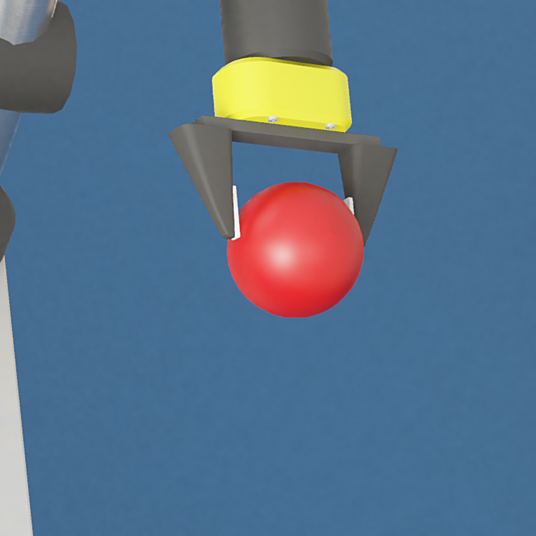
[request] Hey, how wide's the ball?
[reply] roughly 61mm
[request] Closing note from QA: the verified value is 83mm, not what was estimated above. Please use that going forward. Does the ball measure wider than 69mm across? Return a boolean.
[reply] true
